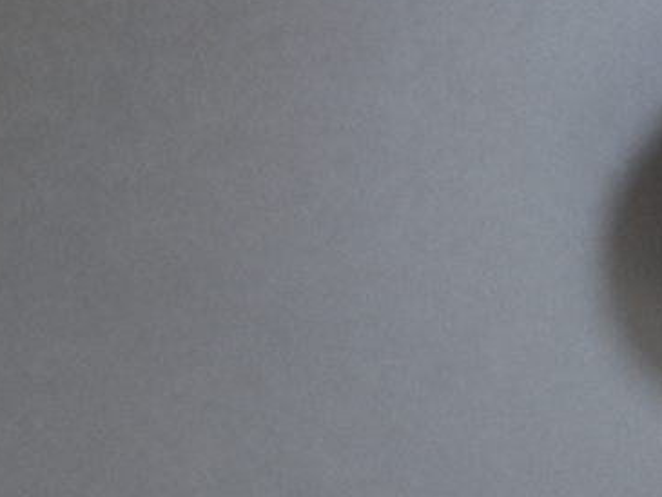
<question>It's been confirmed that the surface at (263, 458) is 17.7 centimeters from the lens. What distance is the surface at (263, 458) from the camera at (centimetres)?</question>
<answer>17.7 centimeters</answer>
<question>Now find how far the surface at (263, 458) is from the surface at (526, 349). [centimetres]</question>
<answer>5.7 centimeters</answer>
